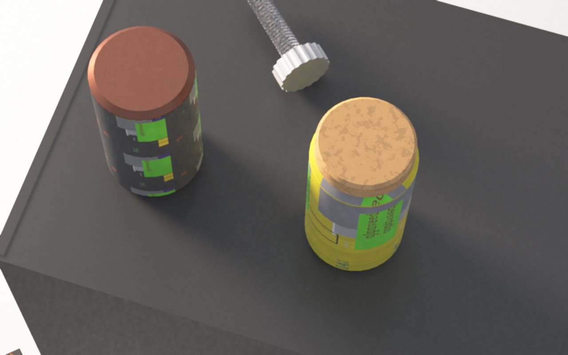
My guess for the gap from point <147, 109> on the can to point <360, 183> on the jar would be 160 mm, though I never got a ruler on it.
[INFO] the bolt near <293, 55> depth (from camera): 967 mm
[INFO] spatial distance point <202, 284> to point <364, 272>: 109 mm
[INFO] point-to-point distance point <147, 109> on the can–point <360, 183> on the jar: 137 mm
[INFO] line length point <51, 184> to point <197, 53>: 142 mm
